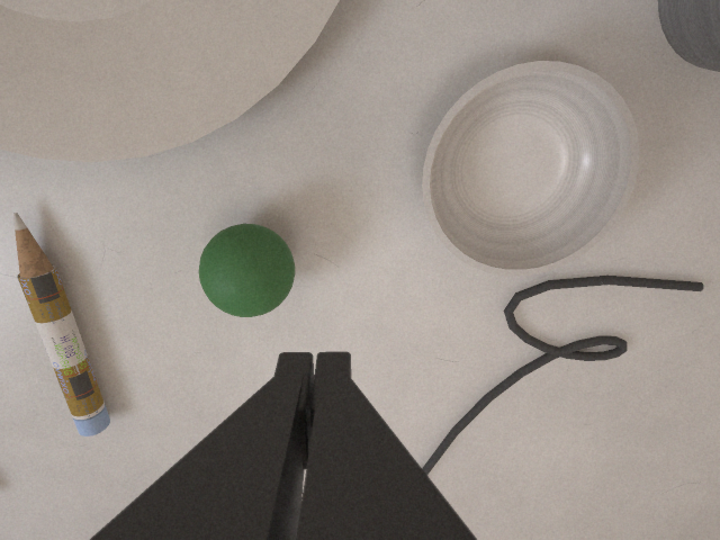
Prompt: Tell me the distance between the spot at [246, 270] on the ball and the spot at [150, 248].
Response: The distance is about 6.5cm.

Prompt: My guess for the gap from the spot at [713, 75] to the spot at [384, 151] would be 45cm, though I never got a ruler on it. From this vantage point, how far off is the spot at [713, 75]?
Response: 19.1cm.

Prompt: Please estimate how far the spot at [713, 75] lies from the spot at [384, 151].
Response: approx 13.6cm

